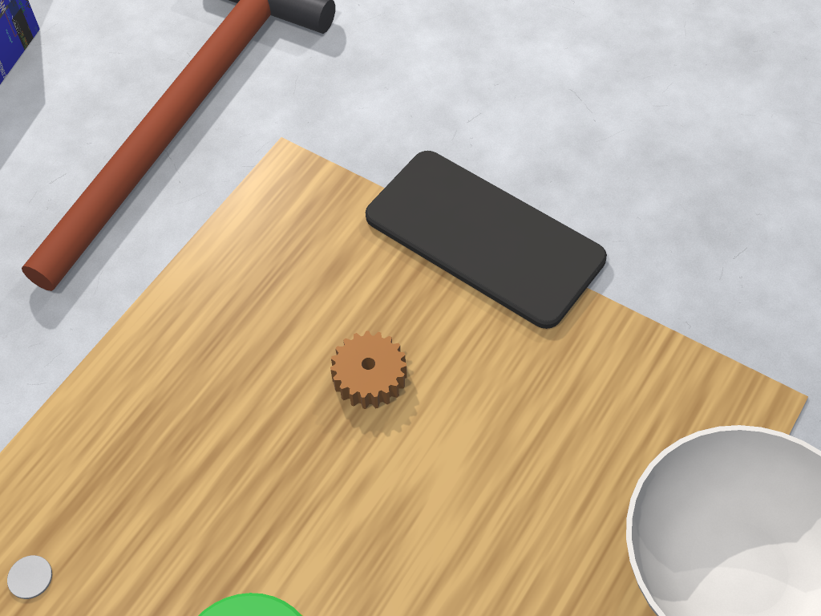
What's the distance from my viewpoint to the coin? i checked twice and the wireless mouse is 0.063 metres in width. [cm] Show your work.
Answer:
True size ≈ 2.5 cm
Endpoints: (13, 593), (46, 560)
Size in pixels = sqrt((46 - 13)^2 + (593 - 560)^2) = 47 px
Focal length ≈ 1130 px
Distance = focal length * true size / size in pixels = 1130 * 2.5 / 47 = 60.1 cm
